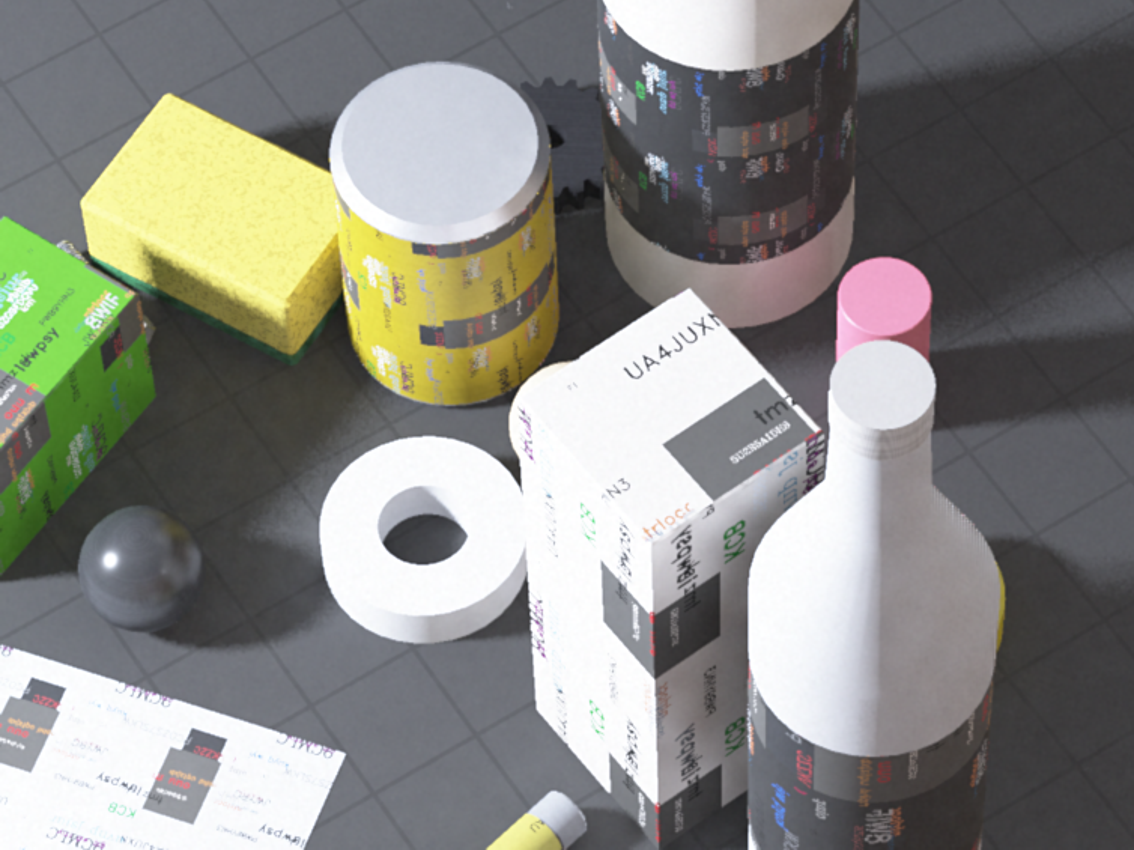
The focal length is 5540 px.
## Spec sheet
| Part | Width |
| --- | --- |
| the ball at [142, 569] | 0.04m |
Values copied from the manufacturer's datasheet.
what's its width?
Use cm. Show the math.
True size: about 4.0 cm (as stated)
No estimate is needed, so the answer is 4.0 cm.
